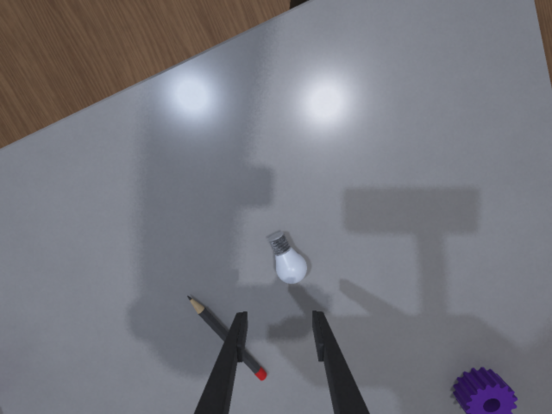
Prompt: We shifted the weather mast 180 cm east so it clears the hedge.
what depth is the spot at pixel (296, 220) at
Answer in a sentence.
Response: The camera is 19.8 cm from the spot at pixel (296, 220).

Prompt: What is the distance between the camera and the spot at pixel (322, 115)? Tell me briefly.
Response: Close to 18.3 cm.

